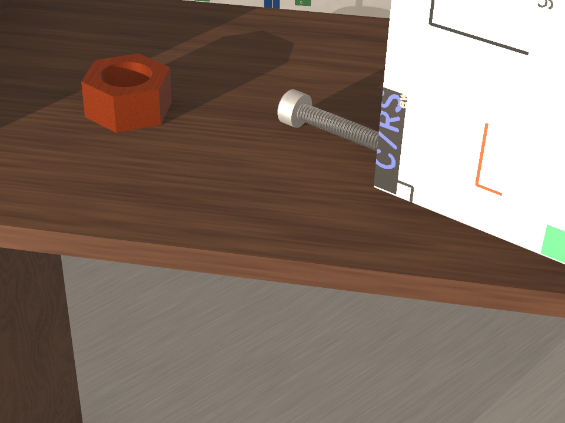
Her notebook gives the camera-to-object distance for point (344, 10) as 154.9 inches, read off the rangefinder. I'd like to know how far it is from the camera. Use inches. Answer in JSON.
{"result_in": 154.9}
